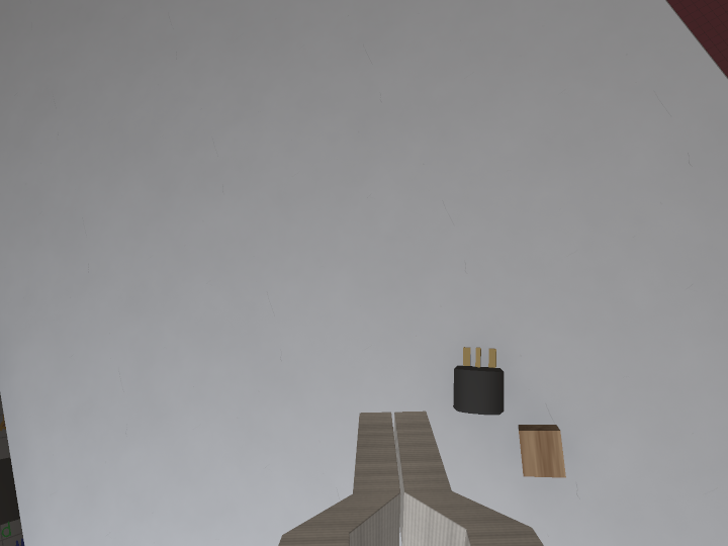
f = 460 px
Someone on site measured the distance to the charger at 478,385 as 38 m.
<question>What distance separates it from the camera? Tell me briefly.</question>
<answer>I think there's been a mix-up: it looks like 37.7 cm, not 38 m.</answer>
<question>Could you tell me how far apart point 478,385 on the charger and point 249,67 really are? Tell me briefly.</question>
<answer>My estimate is 44.8 cm.</answer>
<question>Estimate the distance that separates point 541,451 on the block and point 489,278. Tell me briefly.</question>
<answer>Around 15.1 cm, point to point.</answer>
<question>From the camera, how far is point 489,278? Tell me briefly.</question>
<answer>It's roughly 42.4 cm from the lens.</answer>
